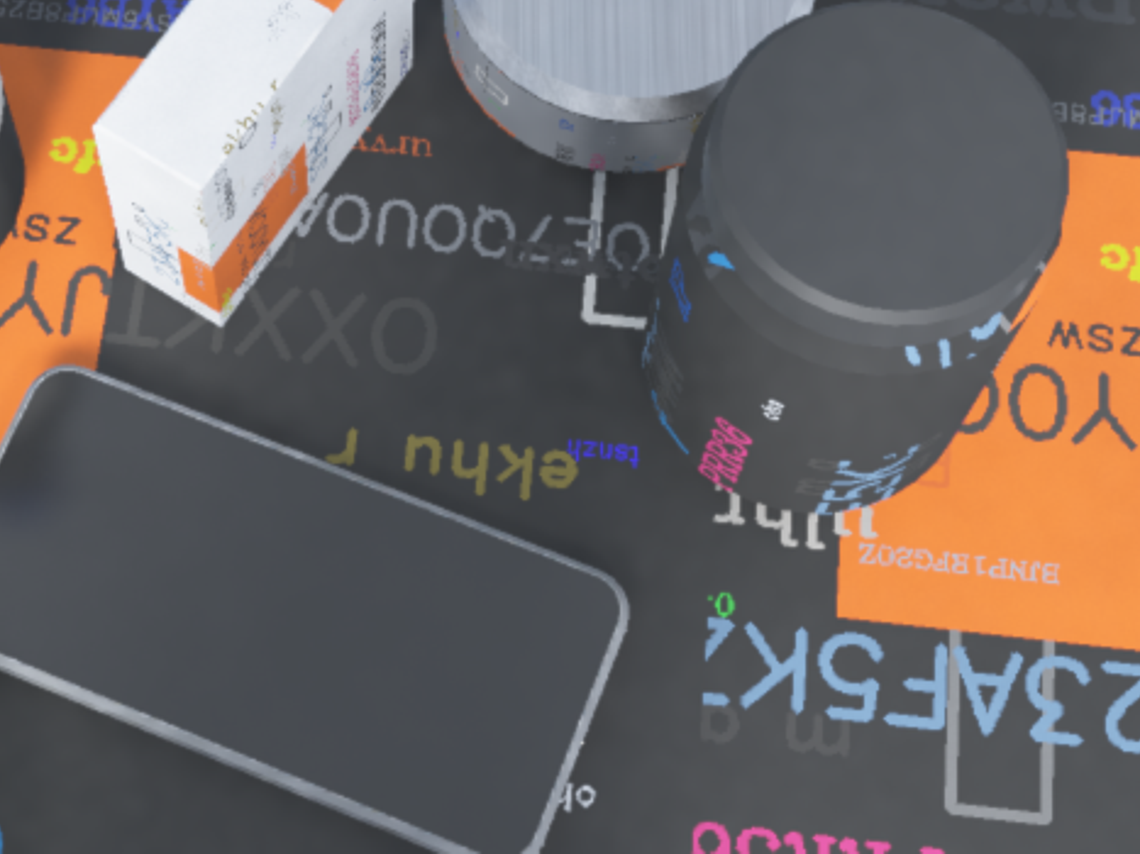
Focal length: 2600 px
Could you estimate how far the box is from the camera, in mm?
That's 533 mm.
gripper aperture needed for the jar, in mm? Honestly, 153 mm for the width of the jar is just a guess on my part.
Probably around 70 mm.
